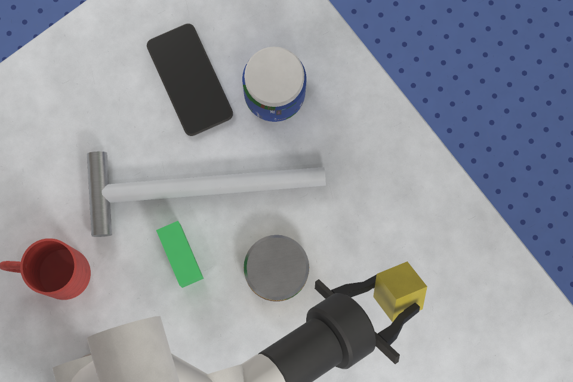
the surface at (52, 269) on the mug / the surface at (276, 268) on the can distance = 0.3 m.
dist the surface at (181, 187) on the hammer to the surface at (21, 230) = 0.2 m.
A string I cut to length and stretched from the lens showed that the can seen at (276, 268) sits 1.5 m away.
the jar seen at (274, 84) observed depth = 1.5 m.
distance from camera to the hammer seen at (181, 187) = 1.5 m.
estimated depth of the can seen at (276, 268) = 1.5 m.
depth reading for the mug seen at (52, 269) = 1.5 m.
